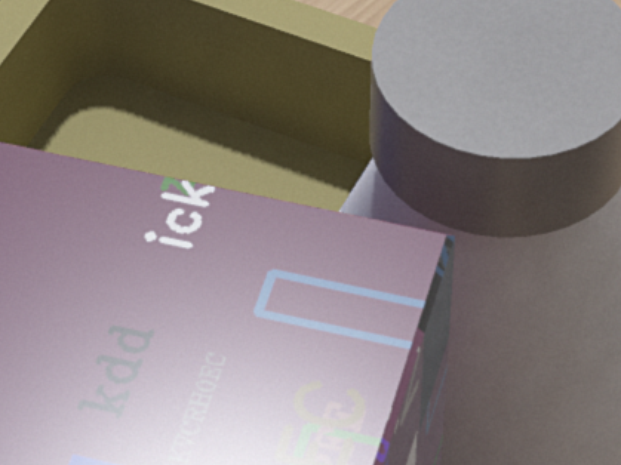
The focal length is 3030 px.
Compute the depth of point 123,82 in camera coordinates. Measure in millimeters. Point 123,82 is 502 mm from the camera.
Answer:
It's 502mm away.
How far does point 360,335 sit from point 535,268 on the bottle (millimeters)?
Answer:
I get 39mm.
